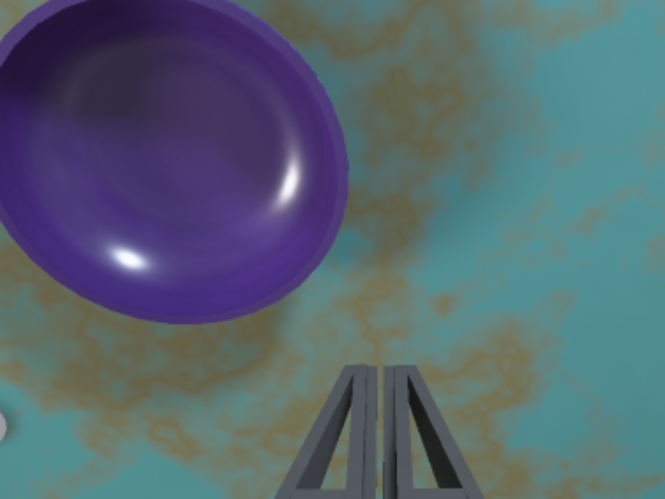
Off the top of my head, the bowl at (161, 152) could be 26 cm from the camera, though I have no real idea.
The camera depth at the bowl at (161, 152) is 23 cm.
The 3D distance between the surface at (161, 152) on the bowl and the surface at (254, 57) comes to 4 cm.
